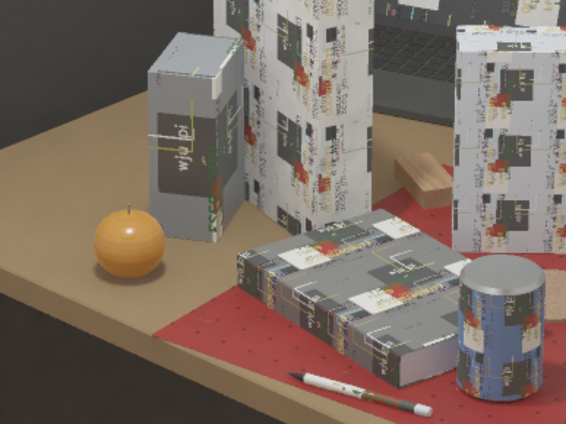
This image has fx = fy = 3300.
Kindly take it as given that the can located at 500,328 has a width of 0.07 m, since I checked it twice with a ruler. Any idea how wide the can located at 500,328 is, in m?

0.07

